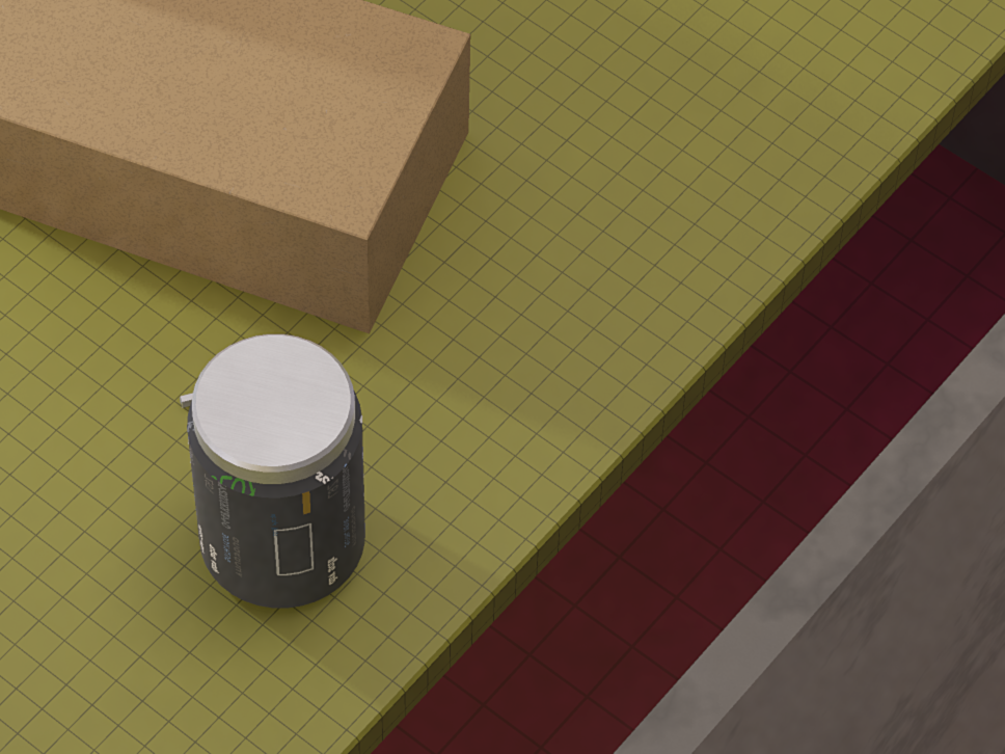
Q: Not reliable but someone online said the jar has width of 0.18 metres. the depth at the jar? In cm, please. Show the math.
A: Real size ≈ 8.1 cm
Opposite edges: (192, 475), (362, 467)
Size in pixels = √((362 - 192)² + (475 - 467)²) = 170 px
Focal length ≈ 3400 px
Distance from the camera = focal length · real size / size in pixels = 3400 · 8.1 / 170 = 162.0 cm
